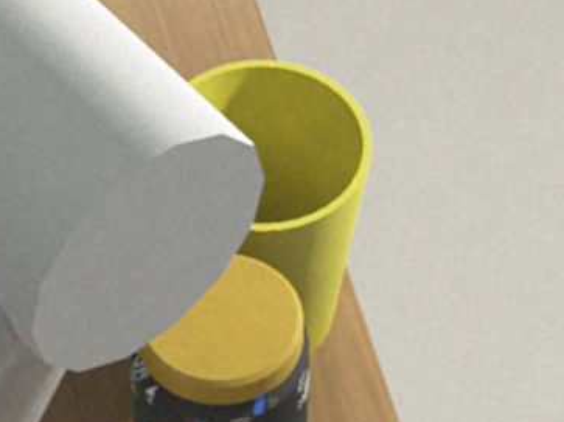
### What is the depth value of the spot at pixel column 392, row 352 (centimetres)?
244.7 centimetres

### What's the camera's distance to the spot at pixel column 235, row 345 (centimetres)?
145.4 centimetres

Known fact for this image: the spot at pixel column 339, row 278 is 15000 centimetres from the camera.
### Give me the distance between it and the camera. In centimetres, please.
15000 centimetres can't be right. It looks like about 158.6 centimetres.

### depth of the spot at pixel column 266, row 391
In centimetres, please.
145.6 centimetres

